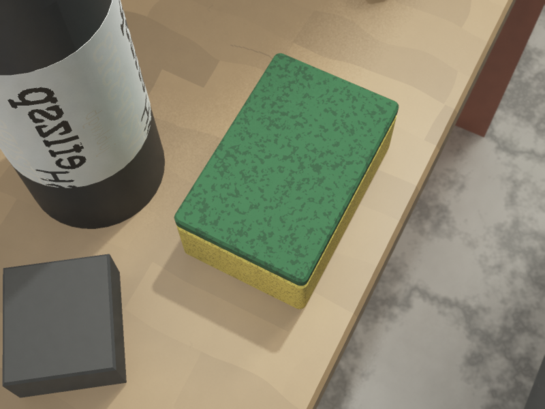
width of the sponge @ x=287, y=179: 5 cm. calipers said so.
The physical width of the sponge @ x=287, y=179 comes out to 5 cm.
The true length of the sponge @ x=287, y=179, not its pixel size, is 8 cm.
